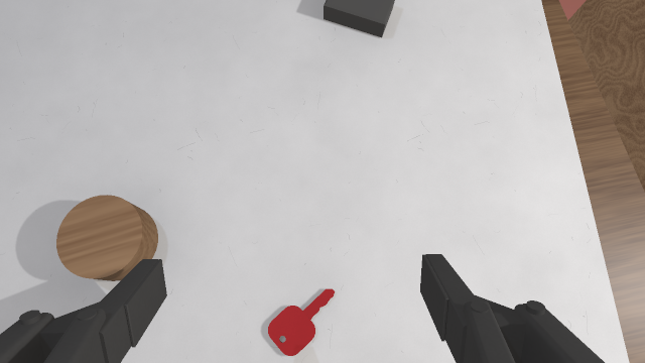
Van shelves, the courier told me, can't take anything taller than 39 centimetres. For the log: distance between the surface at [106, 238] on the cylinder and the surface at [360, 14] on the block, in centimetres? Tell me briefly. That's roughly 23 centimeters.
